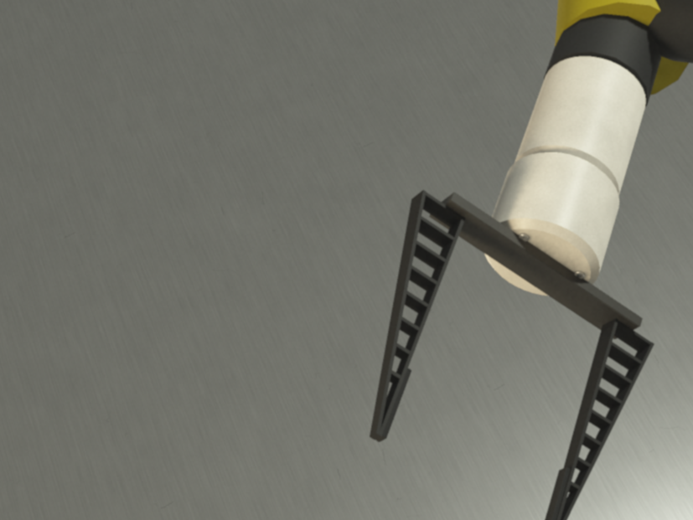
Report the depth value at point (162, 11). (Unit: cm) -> Roughly 188.7 cm
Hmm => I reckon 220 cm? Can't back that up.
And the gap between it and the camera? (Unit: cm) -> Roughly 188.7 cm
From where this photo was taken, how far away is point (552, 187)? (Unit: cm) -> Roughly 66 cm
